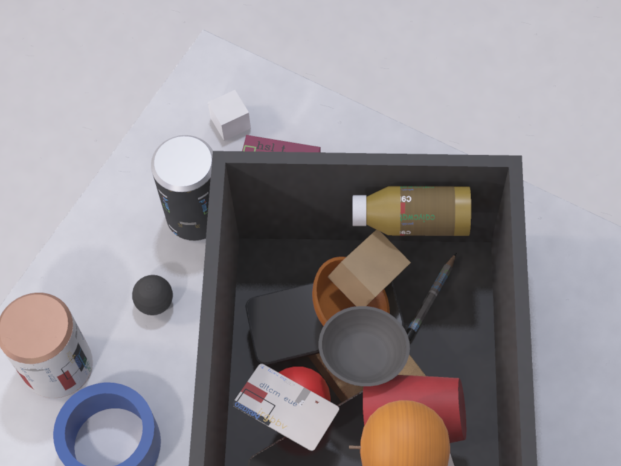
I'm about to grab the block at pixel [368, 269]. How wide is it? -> roughly 47 mm
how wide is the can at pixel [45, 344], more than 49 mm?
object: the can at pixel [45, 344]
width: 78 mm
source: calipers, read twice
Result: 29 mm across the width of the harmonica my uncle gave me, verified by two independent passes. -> yes
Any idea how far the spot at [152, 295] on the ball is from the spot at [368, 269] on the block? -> roughly 259 mm
